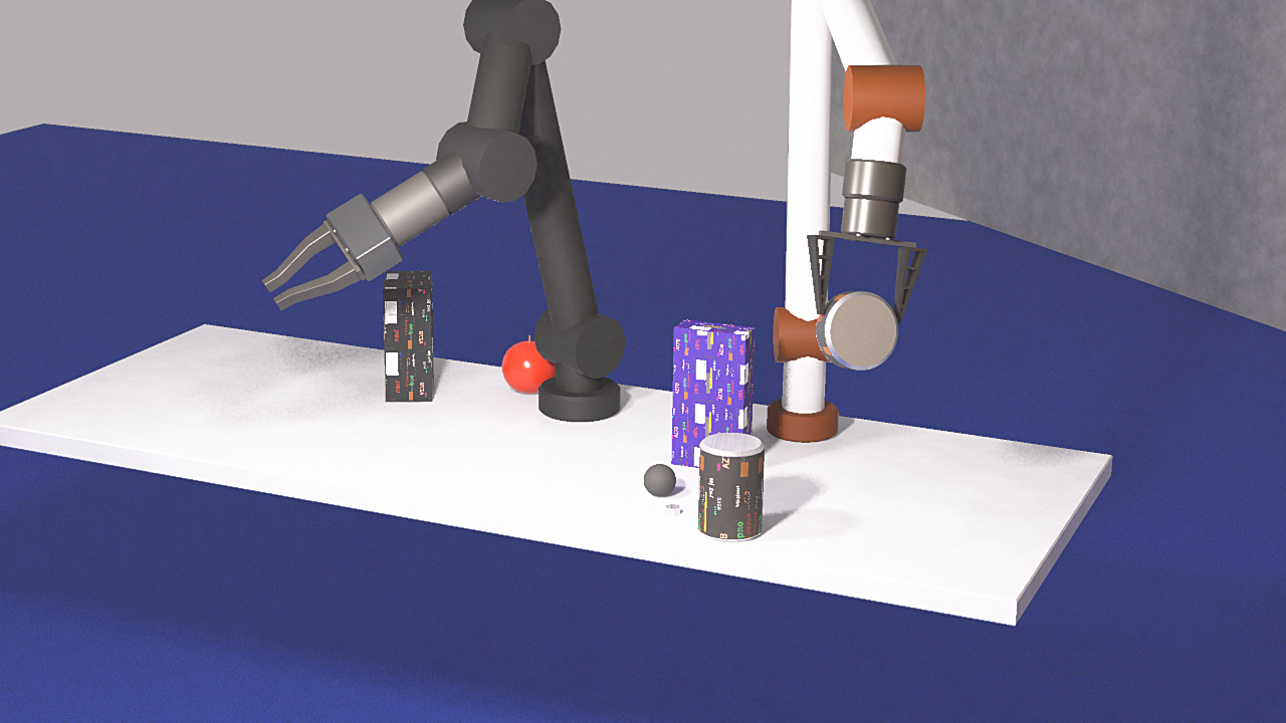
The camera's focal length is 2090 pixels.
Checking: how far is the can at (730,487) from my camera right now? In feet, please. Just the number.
7.8

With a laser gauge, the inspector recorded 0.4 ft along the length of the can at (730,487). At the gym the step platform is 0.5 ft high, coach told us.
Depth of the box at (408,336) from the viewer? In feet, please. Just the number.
9.2

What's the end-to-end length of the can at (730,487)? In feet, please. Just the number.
0.4

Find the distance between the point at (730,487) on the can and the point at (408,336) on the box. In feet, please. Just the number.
2.1

